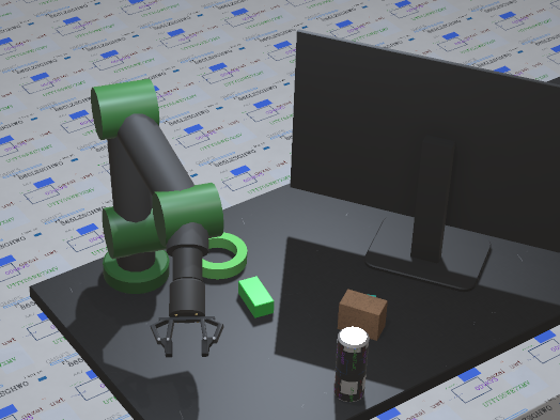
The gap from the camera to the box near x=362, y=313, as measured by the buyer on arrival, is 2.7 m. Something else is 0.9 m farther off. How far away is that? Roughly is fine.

3.6 m

